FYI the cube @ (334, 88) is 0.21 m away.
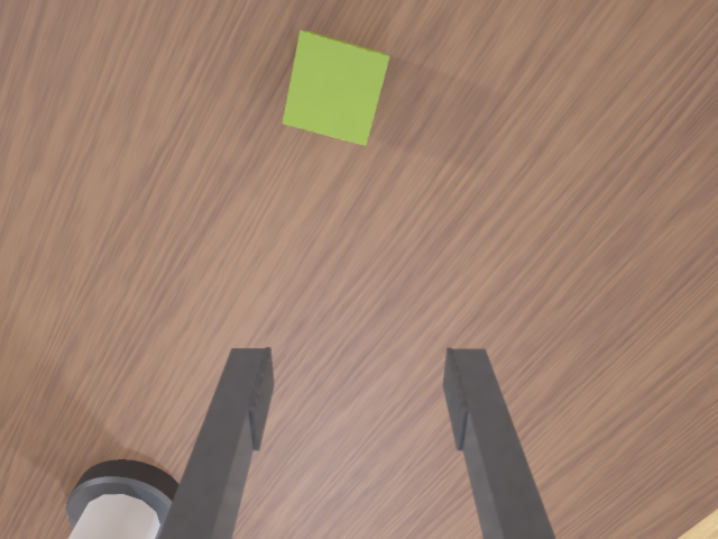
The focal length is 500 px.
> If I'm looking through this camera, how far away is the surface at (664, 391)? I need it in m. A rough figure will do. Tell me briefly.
0.33 m from the camera.
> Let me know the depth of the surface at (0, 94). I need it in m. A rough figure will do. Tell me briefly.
0.25 m.
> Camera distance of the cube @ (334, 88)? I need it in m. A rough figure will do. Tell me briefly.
Depth: 0.21 m.
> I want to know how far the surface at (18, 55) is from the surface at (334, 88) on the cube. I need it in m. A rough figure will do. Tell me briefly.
Straight line: 0.16 m.
